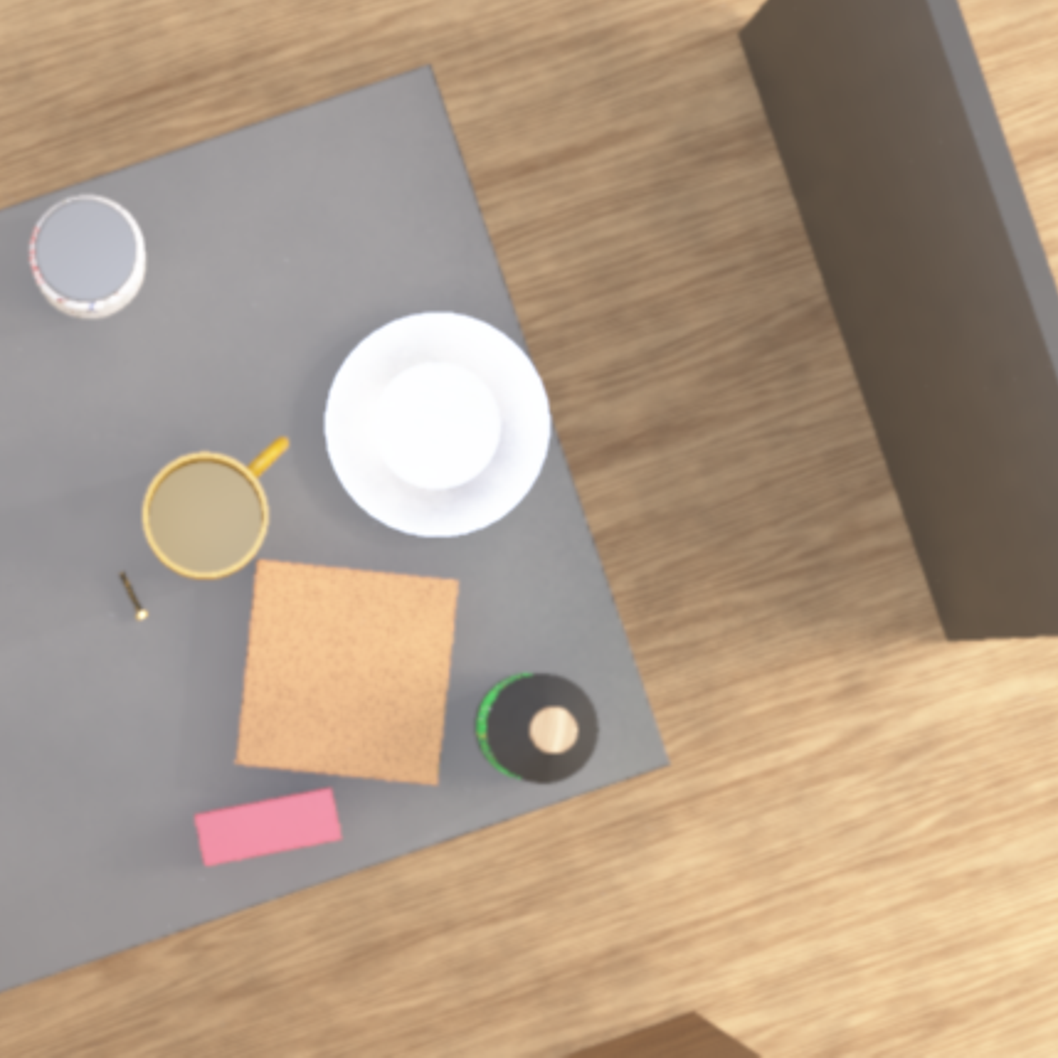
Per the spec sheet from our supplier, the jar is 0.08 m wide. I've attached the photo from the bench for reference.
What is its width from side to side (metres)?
0.08 m

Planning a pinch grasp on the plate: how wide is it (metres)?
0.16 m

